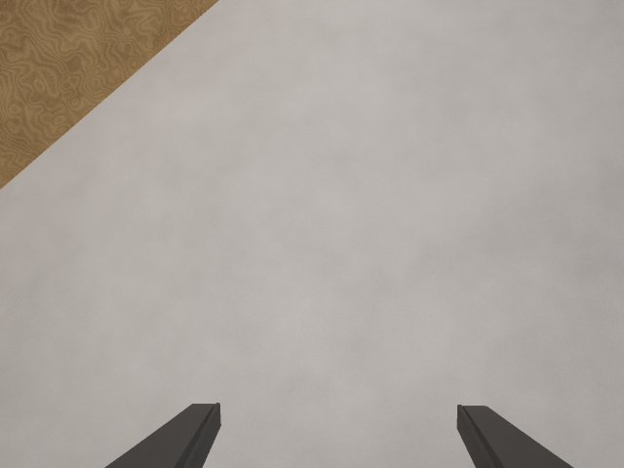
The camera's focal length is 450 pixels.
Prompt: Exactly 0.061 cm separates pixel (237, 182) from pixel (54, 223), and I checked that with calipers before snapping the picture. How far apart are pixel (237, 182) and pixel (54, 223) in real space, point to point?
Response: That 0.061 cm doesn't fit this picture. I'd estimate 10.3 cm.

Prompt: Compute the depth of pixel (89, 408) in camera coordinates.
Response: 20.2 cm

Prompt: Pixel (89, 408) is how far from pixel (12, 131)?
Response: 32.1 cm

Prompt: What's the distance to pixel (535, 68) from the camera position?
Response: 23.3 cm

